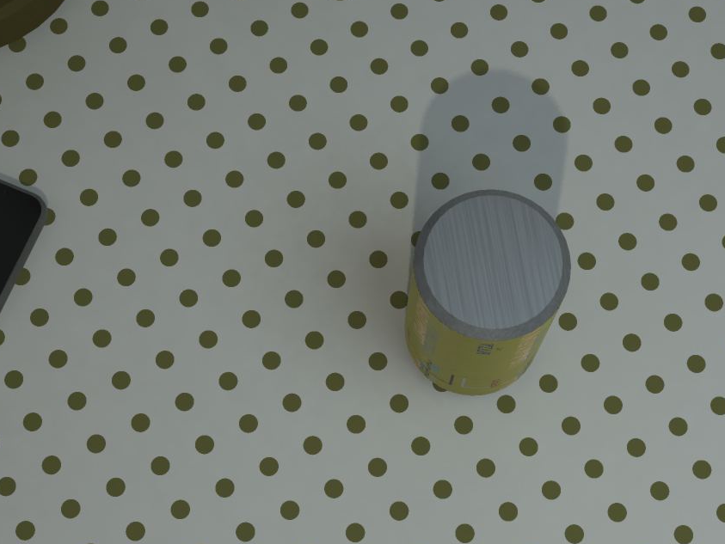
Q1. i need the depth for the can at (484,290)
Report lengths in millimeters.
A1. Roughly 651 millimetres.

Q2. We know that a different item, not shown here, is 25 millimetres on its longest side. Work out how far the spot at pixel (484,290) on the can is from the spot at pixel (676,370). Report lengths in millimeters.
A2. Roughly 160 millimetres.

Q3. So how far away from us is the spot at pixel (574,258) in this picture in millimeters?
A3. I'd estimate 783 millimetres.

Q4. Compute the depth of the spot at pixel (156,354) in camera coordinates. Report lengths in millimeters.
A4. Looks like 768 millimetres.

